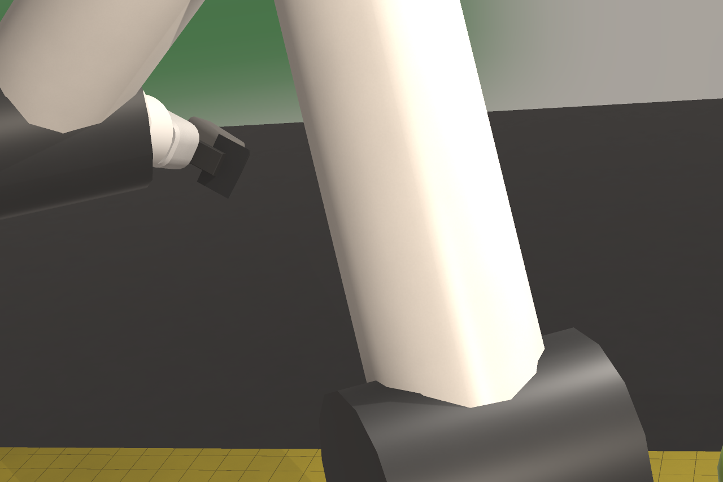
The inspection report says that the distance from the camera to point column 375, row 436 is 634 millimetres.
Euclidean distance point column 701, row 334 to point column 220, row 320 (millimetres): 1214
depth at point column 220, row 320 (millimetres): 3943
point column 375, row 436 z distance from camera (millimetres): 634
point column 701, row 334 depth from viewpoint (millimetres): 3479
